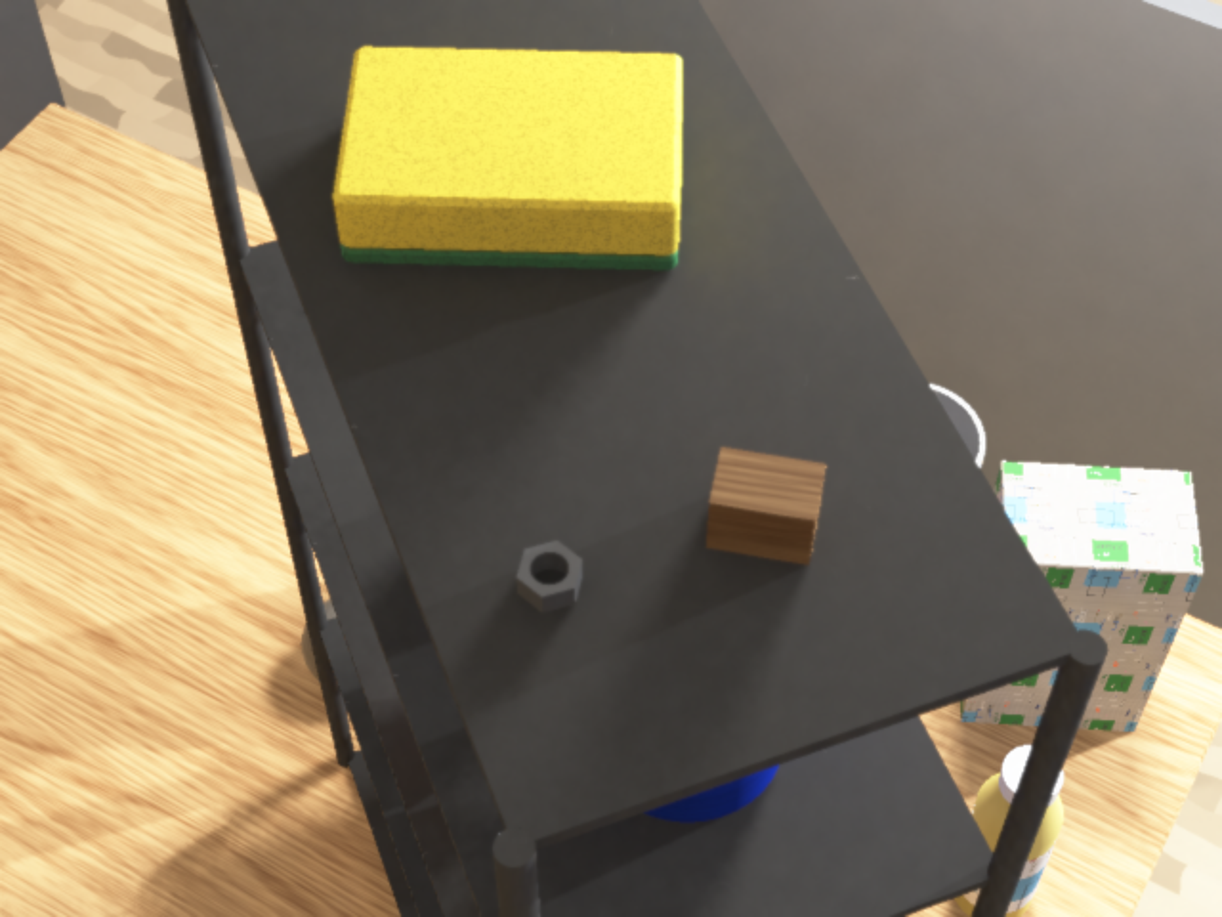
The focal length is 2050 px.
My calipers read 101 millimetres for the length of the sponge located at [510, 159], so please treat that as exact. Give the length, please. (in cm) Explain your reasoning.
Actual size ~ 10.1 cm (from the question)
There's nothing to calculate: the length is 10.1 cm.
